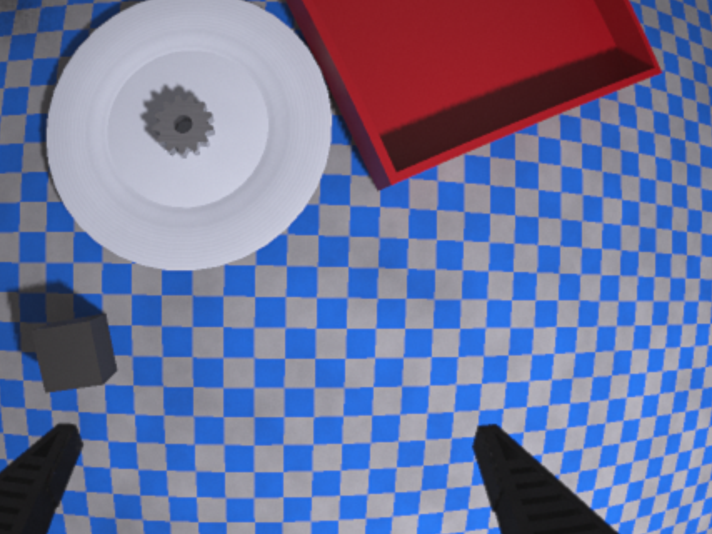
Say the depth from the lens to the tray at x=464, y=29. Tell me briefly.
It's about 401 mm away.

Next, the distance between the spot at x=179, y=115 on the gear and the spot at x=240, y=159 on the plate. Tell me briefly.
approx 54 mm

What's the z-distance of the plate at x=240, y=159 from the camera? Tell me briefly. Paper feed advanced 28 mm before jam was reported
368 mm.

